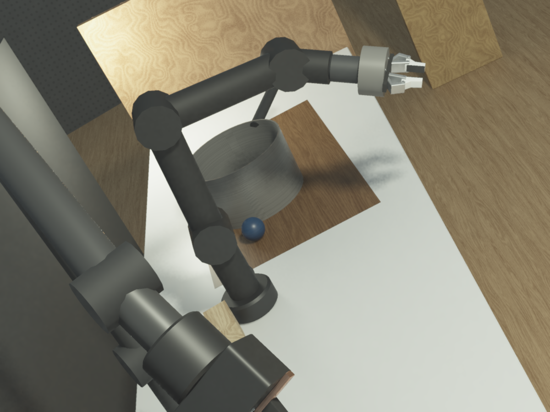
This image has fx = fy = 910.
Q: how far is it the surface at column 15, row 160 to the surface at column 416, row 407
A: About 56.4 cm
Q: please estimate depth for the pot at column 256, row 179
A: About 163.5 cm
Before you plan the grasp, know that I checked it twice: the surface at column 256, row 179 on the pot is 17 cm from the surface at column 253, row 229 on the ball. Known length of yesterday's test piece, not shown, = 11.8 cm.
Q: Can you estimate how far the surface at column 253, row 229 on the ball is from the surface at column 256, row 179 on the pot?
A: 17 cm
